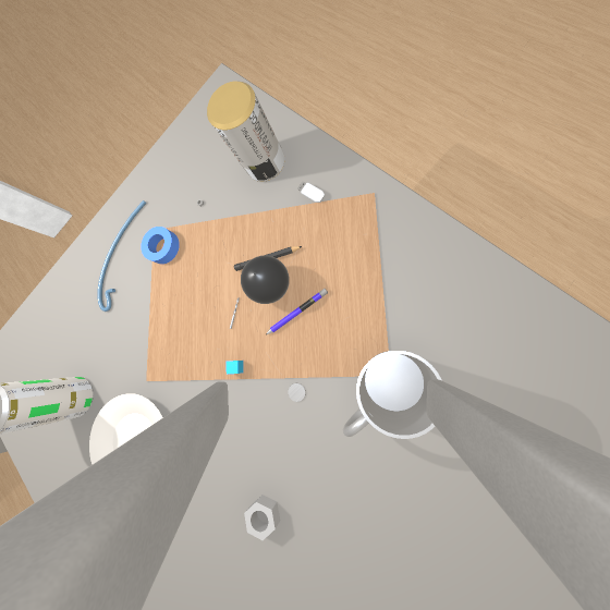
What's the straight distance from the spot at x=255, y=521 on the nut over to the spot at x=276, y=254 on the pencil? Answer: approximately 36.1 cm
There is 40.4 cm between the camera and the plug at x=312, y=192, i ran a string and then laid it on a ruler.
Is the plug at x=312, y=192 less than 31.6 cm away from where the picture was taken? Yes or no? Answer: no
